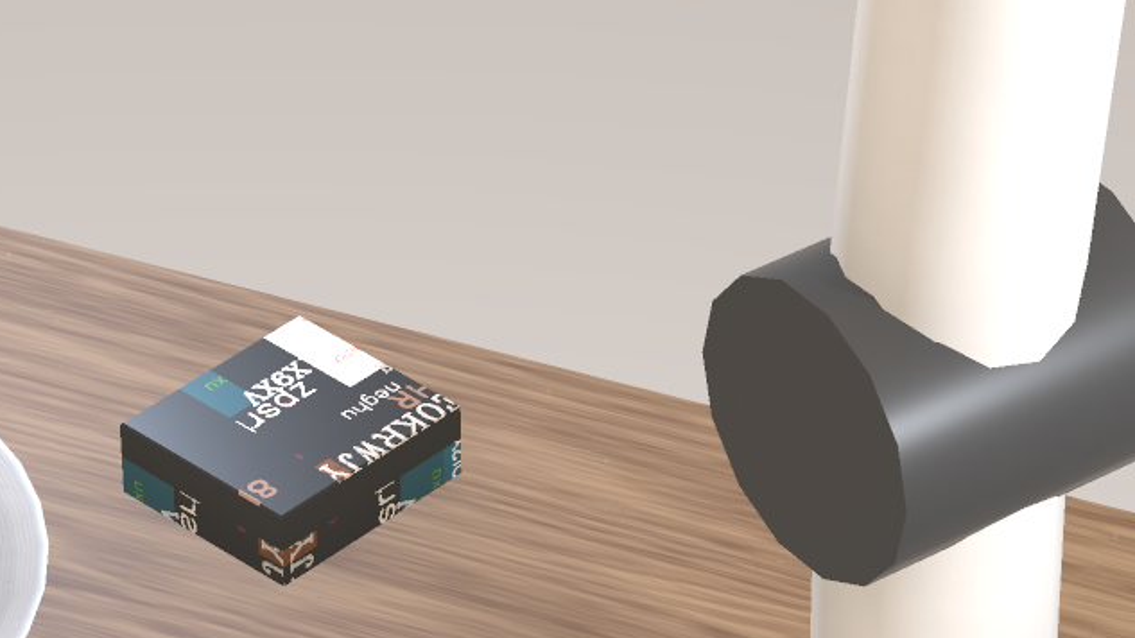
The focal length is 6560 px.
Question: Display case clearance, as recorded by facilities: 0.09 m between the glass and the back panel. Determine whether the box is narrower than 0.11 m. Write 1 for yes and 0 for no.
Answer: 1

